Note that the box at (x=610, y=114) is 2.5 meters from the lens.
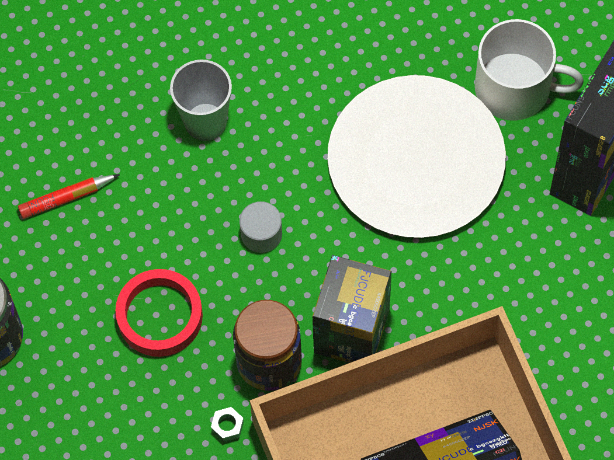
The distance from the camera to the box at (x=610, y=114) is 2.5 meters.
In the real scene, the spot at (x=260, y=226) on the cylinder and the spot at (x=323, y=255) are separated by 0.09 meters, point to point.
